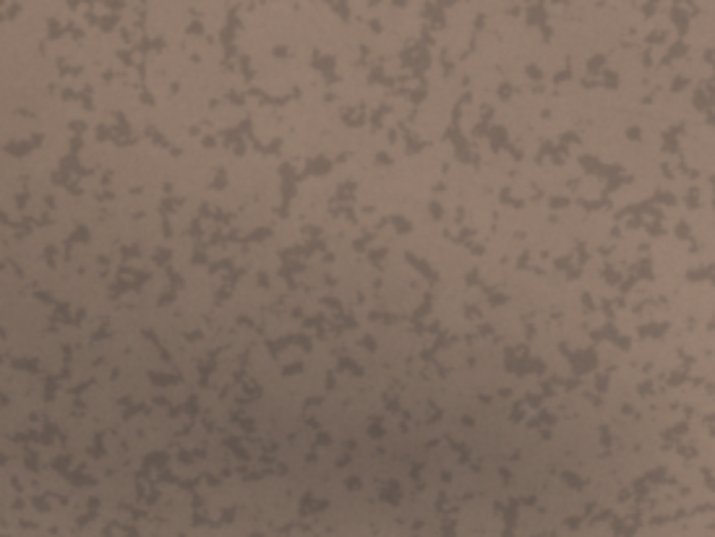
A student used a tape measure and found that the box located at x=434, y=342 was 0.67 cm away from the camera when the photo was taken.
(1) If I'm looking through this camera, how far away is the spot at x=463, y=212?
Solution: Estimated at 8.9 cm.
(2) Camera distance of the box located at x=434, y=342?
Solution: 0.67 cm can't be right. It looks like about 9.2 cm.
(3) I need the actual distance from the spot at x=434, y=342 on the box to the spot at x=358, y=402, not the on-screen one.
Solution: It comes to 0.9 cm.
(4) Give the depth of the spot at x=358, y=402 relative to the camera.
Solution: I'd estimate 9.3 cm.
